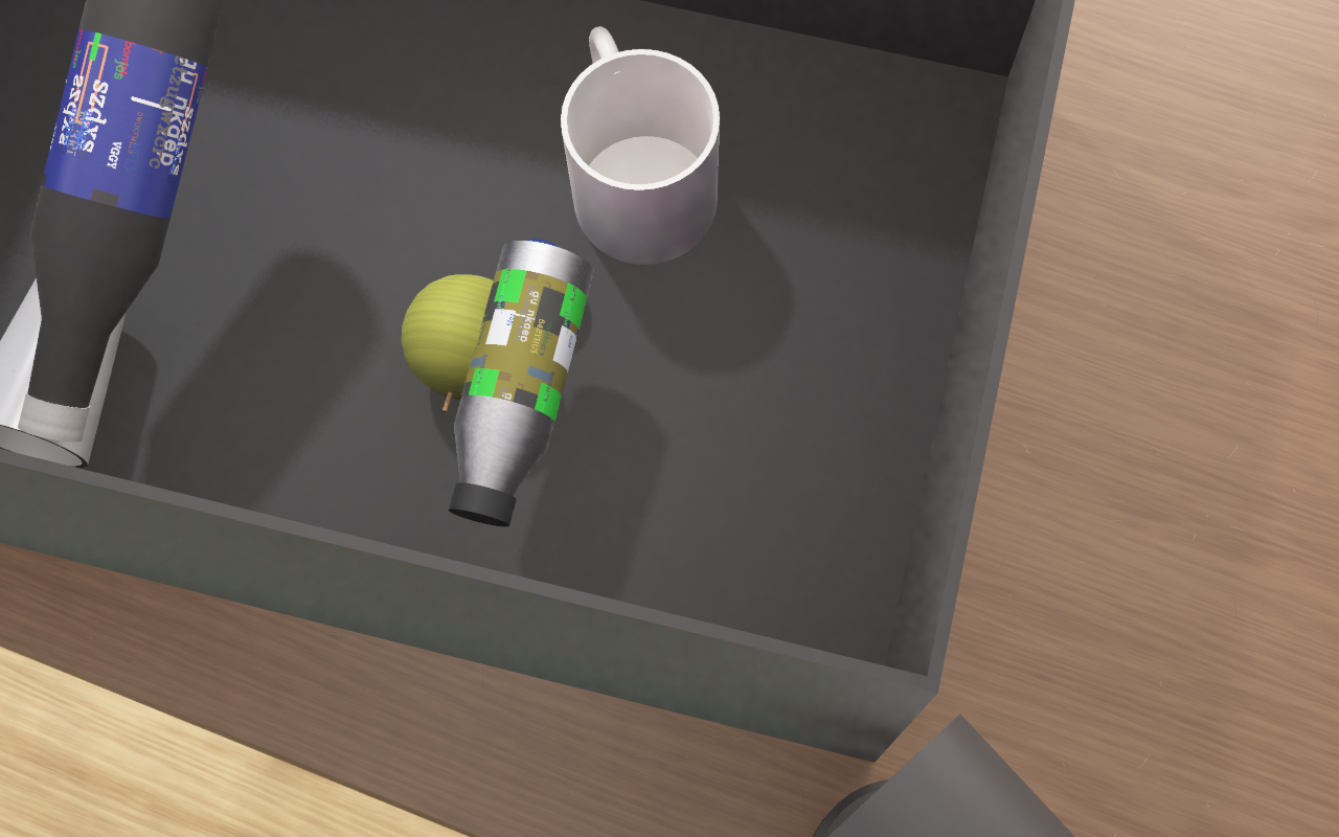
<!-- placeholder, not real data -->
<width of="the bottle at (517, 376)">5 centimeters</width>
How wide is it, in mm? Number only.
45
